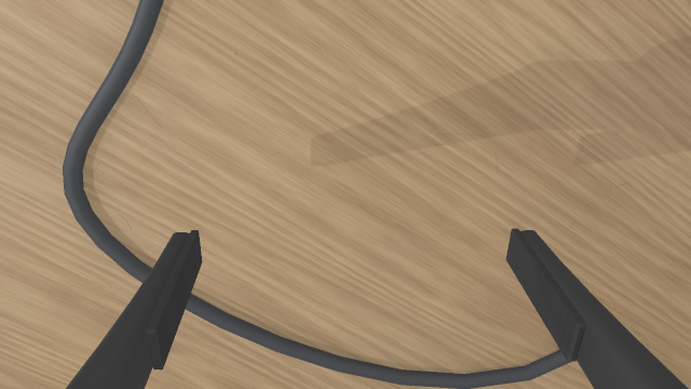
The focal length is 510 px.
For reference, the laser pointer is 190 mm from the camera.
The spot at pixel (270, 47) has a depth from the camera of 160 mm.
